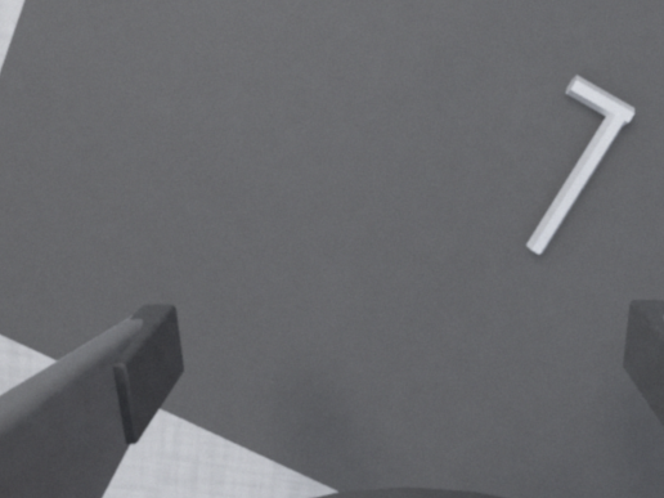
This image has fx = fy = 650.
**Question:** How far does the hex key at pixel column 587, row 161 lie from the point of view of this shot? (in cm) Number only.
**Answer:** 19.5

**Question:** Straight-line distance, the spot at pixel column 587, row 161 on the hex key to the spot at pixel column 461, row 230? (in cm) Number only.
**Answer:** 4.6

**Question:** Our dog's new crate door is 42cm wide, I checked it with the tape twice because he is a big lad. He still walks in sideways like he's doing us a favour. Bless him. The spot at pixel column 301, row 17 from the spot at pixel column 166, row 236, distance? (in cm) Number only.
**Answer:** 8.5

